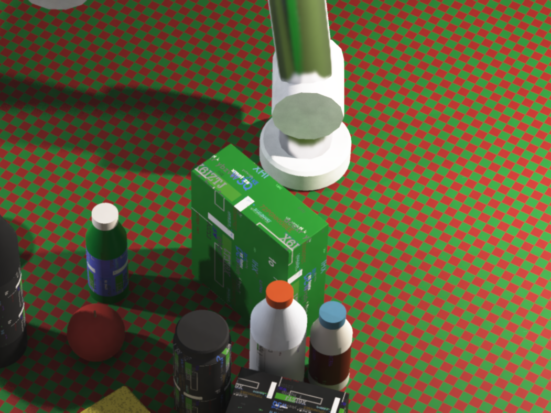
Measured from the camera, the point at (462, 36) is 3.13 m away.
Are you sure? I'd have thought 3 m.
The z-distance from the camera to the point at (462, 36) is 3.13 m.
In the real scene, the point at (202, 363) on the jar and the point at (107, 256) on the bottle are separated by 0.21 m, point to point.
